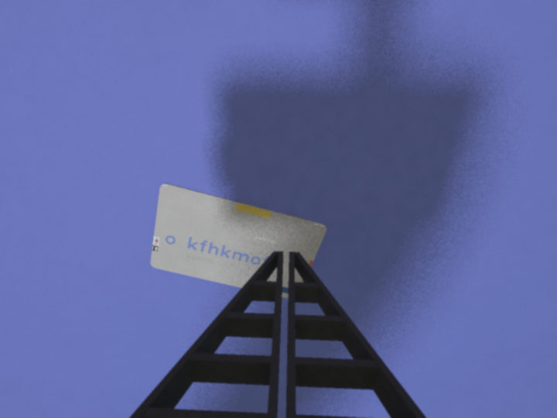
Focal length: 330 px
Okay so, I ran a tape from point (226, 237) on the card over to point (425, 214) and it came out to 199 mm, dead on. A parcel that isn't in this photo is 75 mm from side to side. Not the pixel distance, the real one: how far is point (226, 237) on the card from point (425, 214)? 199 mm.
